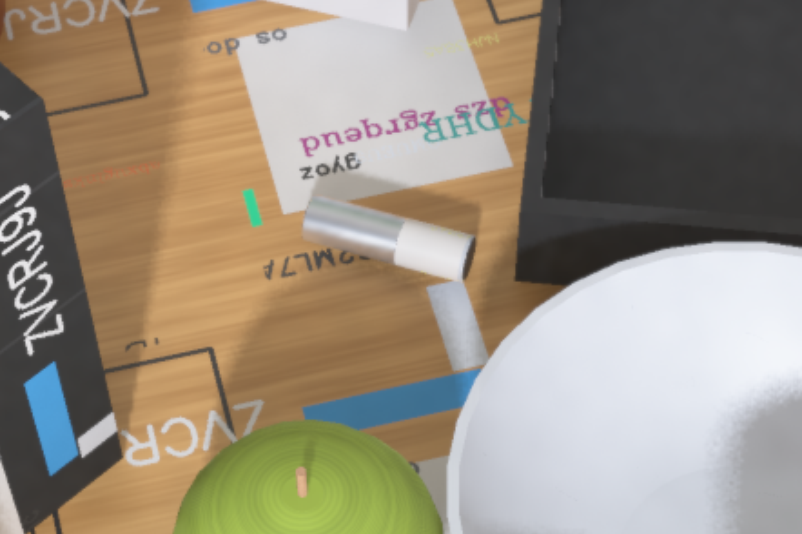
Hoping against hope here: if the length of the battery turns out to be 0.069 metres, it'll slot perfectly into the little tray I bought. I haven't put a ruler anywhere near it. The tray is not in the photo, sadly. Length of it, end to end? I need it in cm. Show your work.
Depth ≈ 61.7 cm
Endpoints: (303, 215), (472, 260)
Size in pixels = √((472 − 303)² + (260 − 215)²) = 175 px
Focal length ≈ 2110 px
Real size = depth × size in pixels ÷ focal length = 61.7 × 175 ÷ 2110 = 5.1 cm
